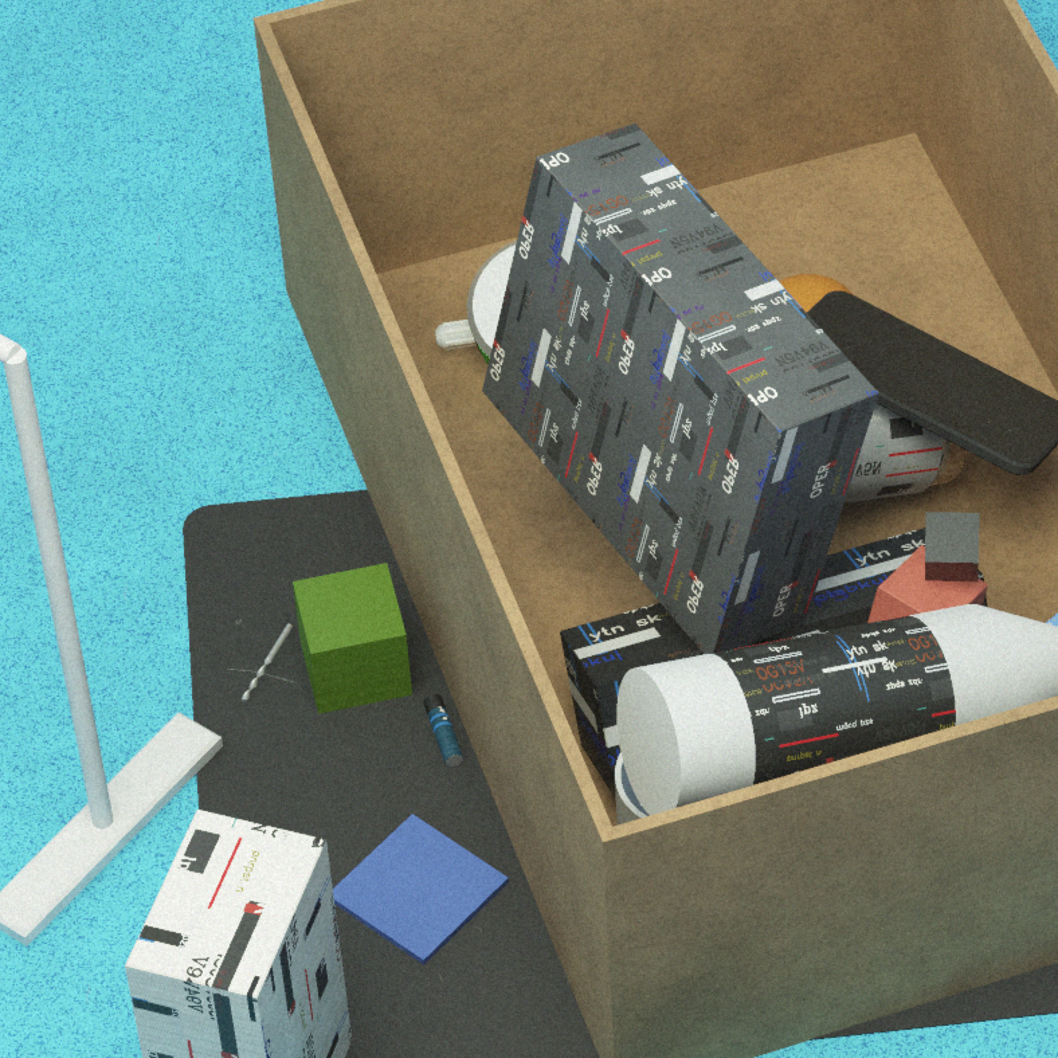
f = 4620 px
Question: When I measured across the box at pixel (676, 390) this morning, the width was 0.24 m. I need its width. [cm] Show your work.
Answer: Physical size = 24.0 cm (given)
Answer: 24.0 cm
